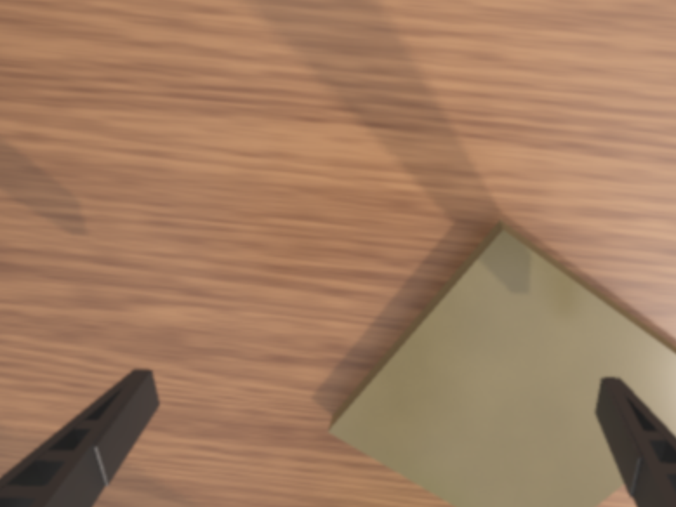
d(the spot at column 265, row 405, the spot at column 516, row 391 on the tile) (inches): 3.1
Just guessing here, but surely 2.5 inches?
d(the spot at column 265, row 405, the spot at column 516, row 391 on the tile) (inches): 3.1
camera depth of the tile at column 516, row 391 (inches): 5.9
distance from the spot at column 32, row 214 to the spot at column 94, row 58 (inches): 1.9
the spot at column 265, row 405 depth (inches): 7
